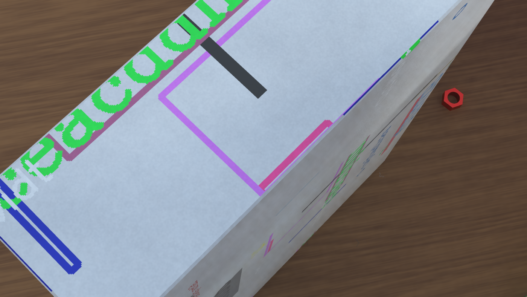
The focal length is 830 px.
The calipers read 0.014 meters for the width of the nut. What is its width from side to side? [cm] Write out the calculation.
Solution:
Physical size = 1.4 cm (your figure)
So the width is 1.4 cm.
